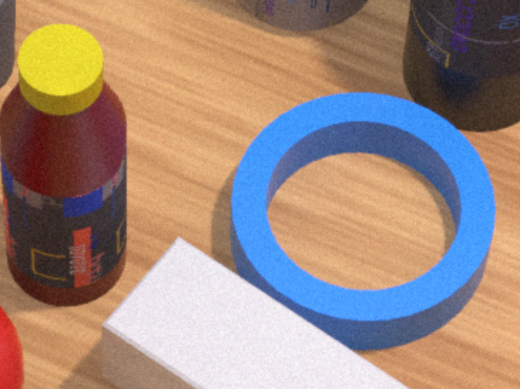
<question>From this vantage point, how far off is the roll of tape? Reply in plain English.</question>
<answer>The camera is 1274 mm from the roll of tape.</answer>
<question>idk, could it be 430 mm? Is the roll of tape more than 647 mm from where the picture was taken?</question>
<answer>yes</answer>
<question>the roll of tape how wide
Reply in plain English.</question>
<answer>Around 105 mm, I'd say.</answer>
